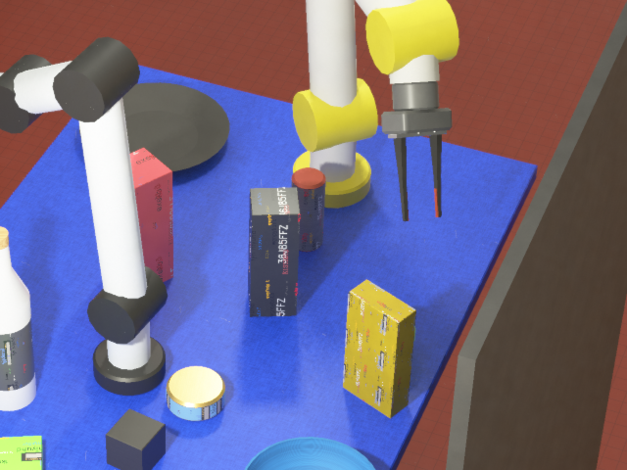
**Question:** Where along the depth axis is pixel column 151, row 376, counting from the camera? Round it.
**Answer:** 3 m

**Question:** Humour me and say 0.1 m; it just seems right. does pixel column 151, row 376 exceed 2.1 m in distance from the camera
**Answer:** yes

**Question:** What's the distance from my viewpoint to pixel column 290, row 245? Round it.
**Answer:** 3.1 m

